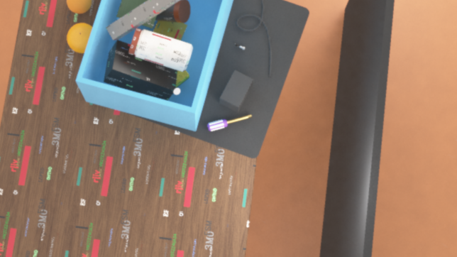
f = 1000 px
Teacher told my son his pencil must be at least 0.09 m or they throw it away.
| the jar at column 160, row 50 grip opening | 0.07 m |
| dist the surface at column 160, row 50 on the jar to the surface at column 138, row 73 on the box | 0.08 m |
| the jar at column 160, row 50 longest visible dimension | 0.15 m |
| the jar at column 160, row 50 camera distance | 2.46 m |
